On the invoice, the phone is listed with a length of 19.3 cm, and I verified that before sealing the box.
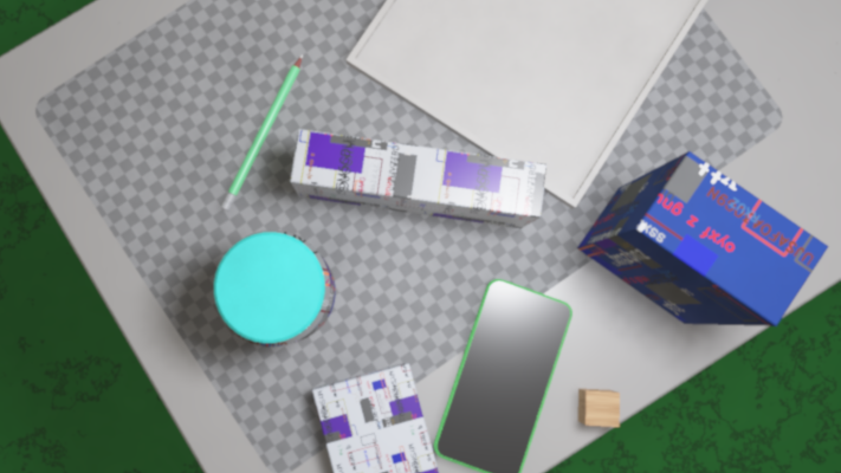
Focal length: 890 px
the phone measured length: 19.3 cm.
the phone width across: 9.3 cm.
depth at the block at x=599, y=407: 89.7 cm.
